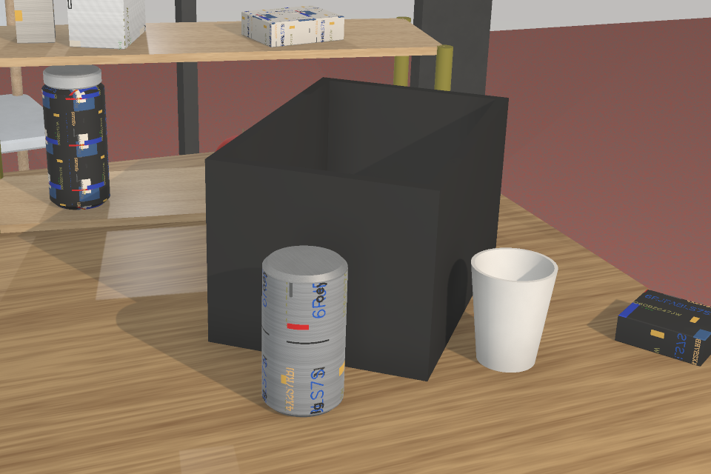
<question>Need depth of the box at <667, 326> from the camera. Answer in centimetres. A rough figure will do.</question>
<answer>100 cm</answer>
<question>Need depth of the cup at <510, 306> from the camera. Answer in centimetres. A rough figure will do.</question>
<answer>93 cm</answer>
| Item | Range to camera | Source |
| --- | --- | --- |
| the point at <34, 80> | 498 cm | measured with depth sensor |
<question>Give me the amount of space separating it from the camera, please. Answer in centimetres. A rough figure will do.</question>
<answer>498 cm</answer>
